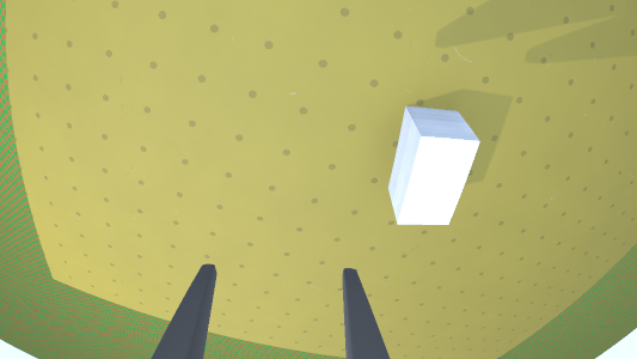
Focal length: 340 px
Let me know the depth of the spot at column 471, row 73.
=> 23 centimeters
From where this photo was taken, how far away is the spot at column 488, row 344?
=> 52 centimeters
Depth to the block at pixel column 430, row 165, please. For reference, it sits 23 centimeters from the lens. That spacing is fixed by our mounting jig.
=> 23 centimeters
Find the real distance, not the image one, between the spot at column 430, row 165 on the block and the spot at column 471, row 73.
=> 8 centimeters
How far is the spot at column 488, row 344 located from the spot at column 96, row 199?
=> 65.2 centimeters
